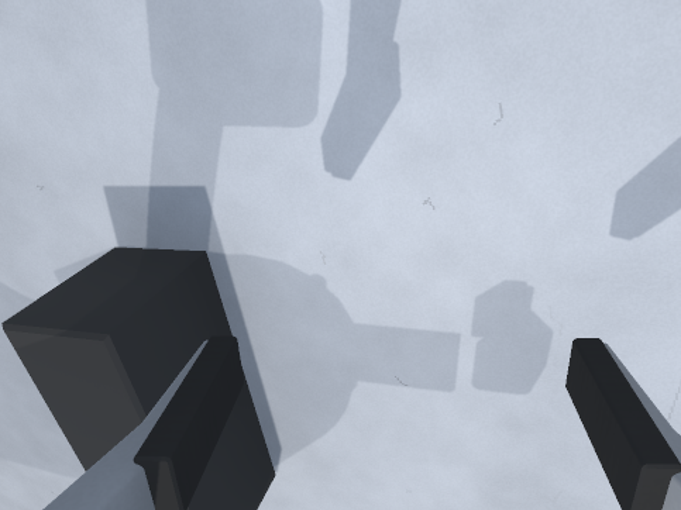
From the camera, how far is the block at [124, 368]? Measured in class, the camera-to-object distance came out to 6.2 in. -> 6.2 in
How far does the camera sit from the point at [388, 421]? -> 8.1 in
